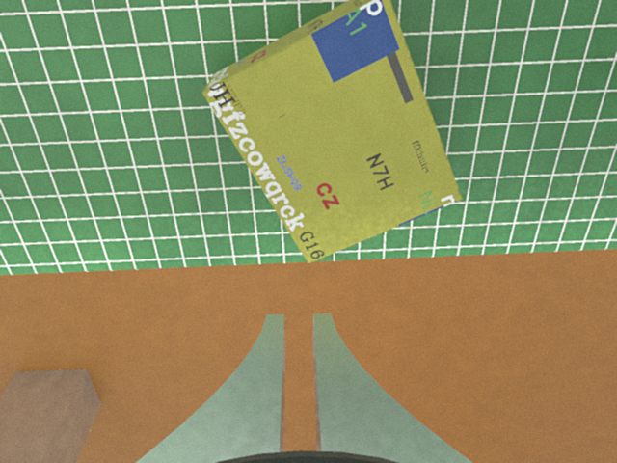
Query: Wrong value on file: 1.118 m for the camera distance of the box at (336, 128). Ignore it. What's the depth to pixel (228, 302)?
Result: Its depth is about 1.425 m.
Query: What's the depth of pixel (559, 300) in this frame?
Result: Around 1.455 m.
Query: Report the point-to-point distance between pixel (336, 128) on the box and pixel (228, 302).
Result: Around 1.266 m.
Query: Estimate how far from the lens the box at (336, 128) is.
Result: Roughly 0.215 m.
